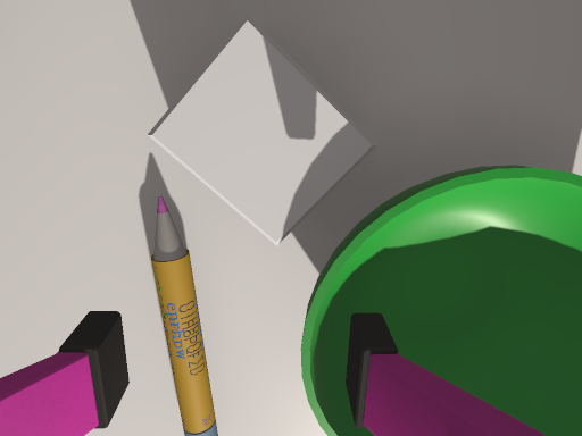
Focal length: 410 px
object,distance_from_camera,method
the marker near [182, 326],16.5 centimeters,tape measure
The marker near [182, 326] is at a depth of 16.5 centimeters.
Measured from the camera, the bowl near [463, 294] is 17.4 centimeters away.
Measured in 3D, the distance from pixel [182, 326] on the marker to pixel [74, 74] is 10.3 centimeters.
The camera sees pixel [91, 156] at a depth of 15.8 centimeters.
